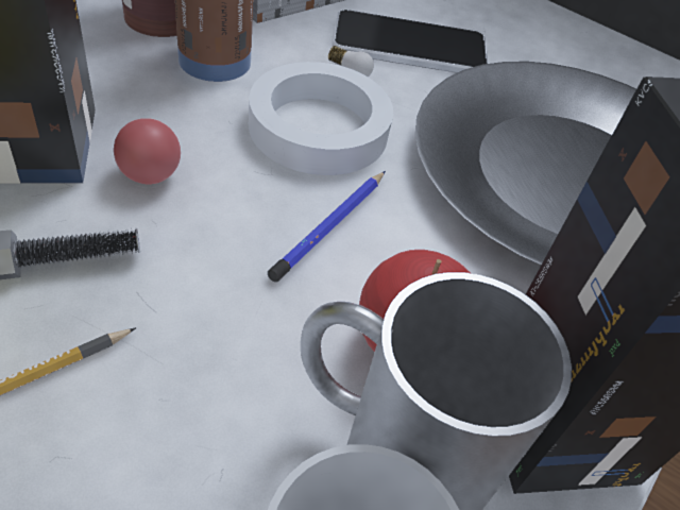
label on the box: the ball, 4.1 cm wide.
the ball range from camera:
41.9 cm
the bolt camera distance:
38.3 cm
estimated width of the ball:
4.1 cm
